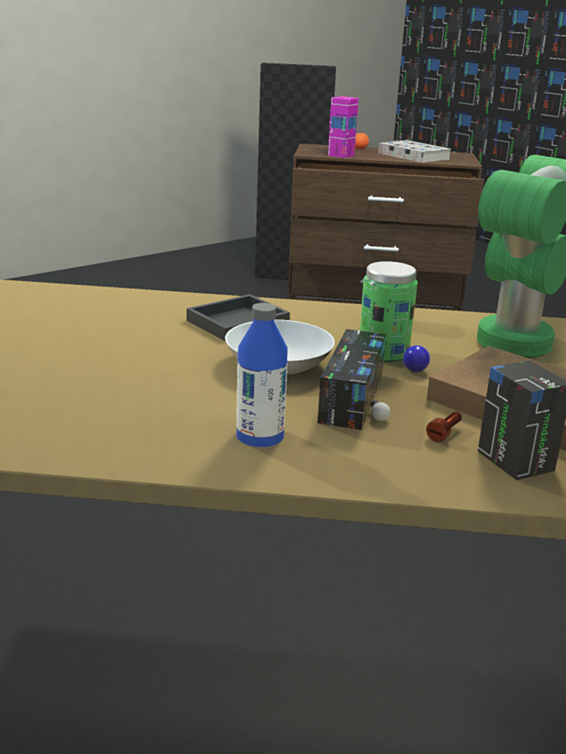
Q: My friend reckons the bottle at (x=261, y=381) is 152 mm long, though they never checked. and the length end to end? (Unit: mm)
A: 189
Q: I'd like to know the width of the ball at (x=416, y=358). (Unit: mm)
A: 41
